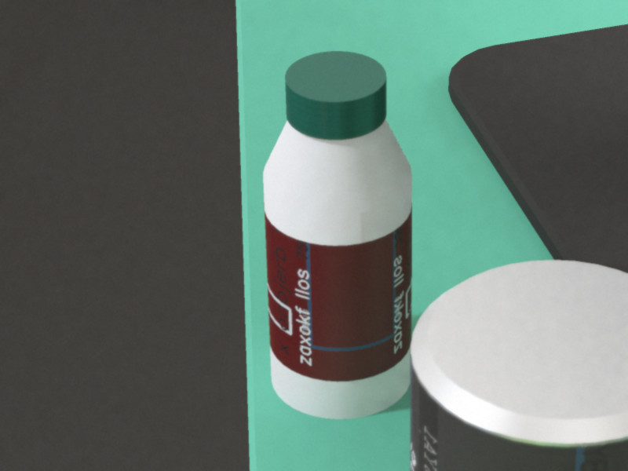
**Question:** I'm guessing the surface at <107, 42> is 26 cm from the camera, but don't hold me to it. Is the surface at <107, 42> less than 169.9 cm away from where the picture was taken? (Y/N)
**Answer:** N

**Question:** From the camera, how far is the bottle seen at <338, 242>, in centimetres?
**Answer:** Roughly 66.7 cm

